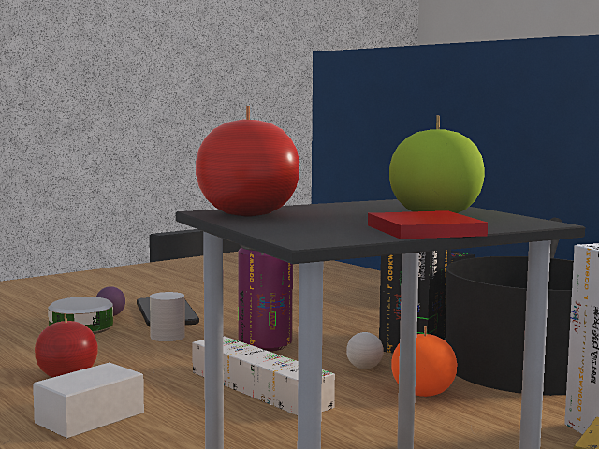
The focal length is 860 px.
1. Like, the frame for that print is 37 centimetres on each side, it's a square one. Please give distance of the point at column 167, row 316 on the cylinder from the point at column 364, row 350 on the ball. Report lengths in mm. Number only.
275
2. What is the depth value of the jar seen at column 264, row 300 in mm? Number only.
1047
